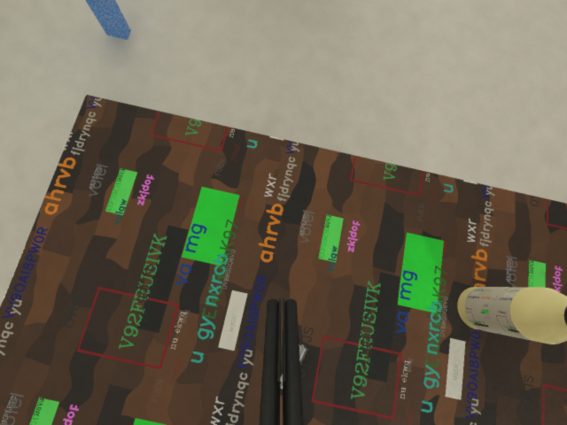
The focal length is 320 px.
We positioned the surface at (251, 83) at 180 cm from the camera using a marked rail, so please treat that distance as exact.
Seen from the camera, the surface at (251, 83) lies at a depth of 180 cm.
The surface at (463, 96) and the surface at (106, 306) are 207.5 cm apart.
